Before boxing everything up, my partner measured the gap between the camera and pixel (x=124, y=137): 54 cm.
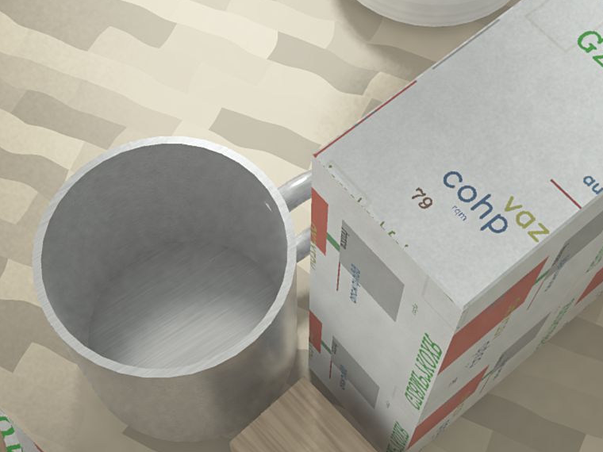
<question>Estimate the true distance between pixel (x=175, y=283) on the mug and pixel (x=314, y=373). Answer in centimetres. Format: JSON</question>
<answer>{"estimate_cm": 8}</answer>
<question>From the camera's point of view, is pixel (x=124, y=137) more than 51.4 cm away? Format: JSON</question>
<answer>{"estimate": true}</answer>
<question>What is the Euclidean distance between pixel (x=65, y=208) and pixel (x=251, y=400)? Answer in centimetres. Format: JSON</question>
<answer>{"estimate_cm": 11.5}</answer>
